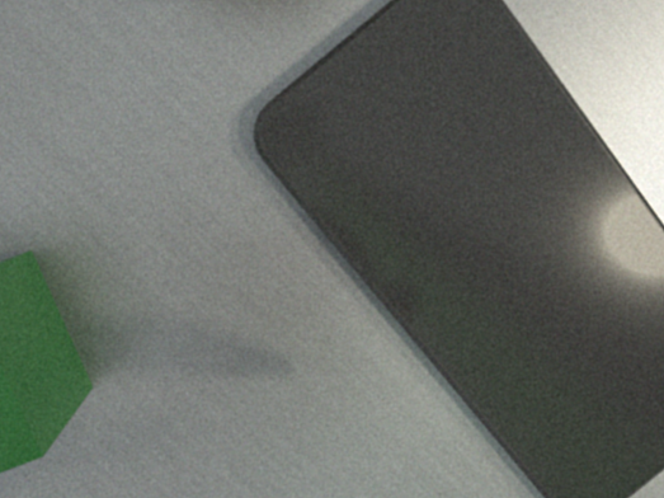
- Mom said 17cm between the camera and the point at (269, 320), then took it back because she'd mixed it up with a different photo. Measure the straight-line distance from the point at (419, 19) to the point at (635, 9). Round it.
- about 6cm
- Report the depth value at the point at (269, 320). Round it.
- about 19cm
